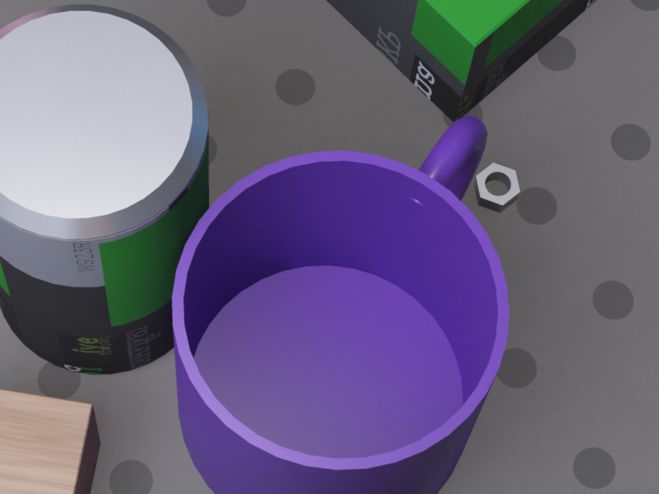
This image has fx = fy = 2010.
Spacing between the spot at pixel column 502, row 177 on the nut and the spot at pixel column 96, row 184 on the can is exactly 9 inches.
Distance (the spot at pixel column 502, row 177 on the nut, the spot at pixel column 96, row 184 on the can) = 9 inches
